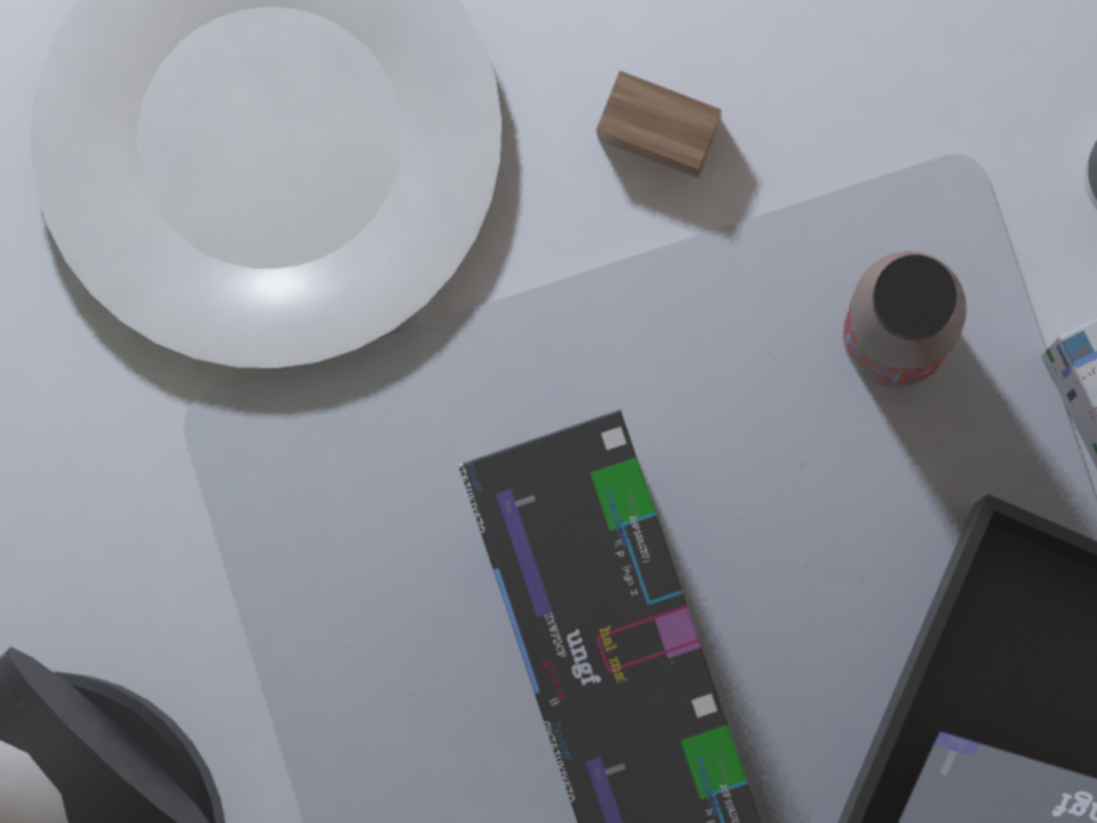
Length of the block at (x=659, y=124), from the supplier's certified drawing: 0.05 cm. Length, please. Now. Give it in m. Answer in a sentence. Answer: Roughly 0.05 m. The 0.05 cm figure must have the wrong number or unit.
